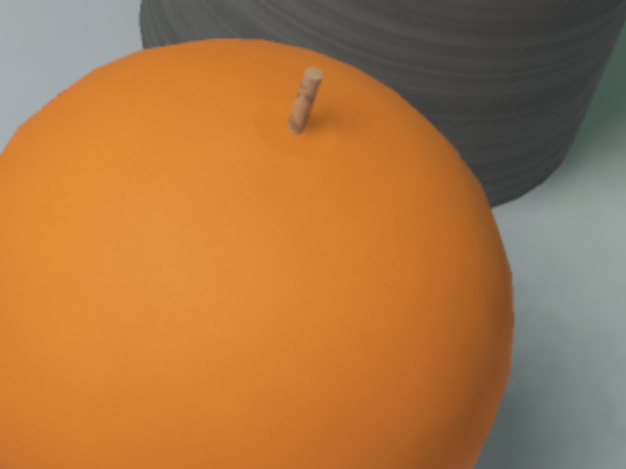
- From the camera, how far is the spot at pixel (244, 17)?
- around 50.1 cm
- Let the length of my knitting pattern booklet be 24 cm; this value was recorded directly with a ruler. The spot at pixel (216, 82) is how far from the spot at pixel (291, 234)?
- around 2.9 cm
